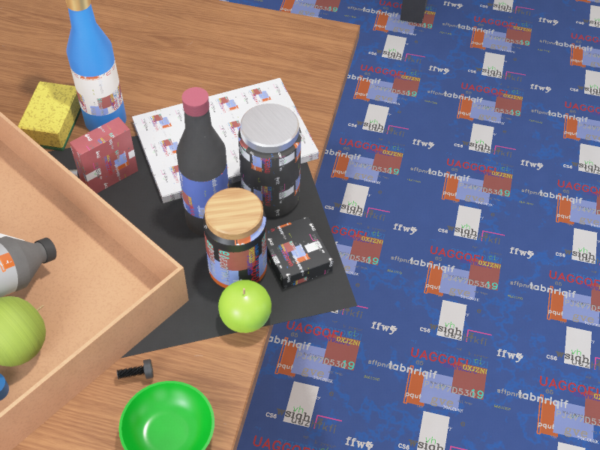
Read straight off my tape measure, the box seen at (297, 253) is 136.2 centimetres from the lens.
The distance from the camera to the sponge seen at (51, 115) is 149.8 centimetres.
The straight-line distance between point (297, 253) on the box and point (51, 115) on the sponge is 49.2 centimetres.
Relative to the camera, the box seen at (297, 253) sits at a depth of 136.2 centimetres.
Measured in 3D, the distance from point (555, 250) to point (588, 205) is 19.1 centimetres.
